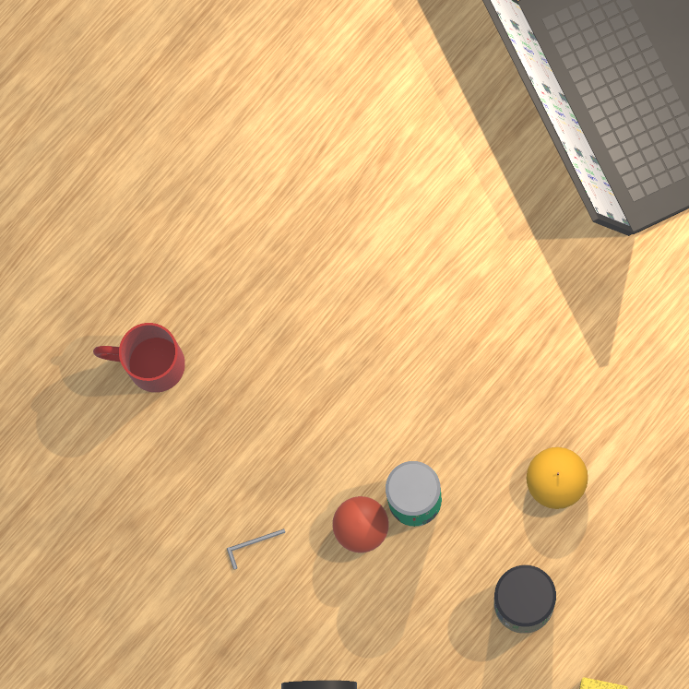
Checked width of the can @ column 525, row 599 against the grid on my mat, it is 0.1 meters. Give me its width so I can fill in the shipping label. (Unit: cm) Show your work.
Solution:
Actual span ≈ 10.0 cm (from the question)
Answer: 10.0 cm
